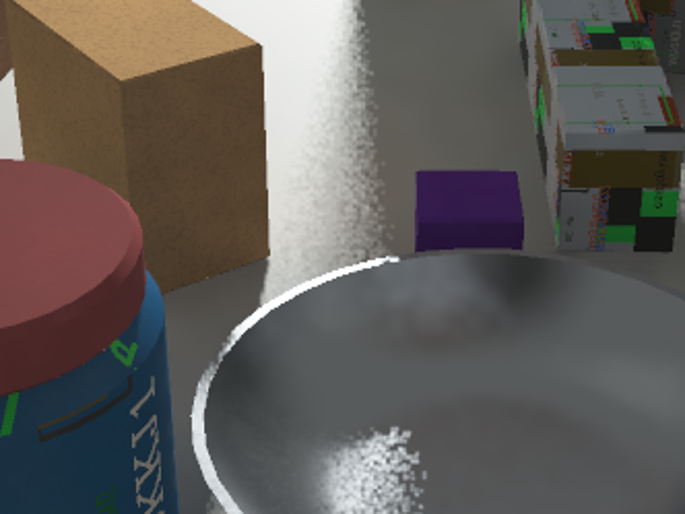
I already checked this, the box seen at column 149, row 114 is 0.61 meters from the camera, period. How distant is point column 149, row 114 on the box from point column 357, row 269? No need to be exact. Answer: ~0.1 meters.
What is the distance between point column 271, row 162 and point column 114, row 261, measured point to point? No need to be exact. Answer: ~0.35 meters.
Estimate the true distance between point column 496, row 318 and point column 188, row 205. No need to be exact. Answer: ~0.13 meters.
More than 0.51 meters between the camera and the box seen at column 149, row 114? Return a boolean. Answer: True
